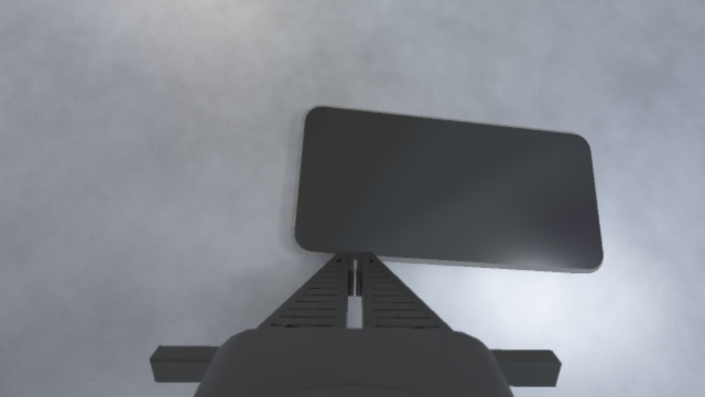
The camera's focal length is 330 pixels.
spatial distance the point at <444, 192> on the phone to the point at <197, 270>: 12.1 cm
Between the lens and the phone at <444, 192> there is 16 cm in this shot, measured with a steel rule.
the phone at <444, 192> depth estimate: 16 cm
